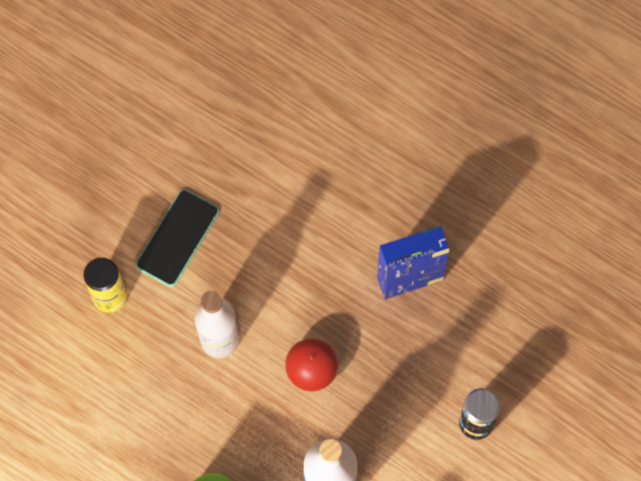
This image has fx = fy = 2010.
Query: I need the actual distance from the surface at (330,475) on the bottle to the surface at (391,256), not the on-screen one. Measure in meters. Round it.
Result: 0.3
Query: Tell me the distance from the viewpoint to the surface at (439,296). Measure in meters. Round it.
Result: 3.1
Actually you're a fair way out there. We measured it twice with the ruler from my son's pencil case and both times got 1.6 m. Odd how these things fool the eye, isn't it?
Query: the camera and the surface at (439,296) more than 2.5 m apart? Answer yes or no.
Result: no
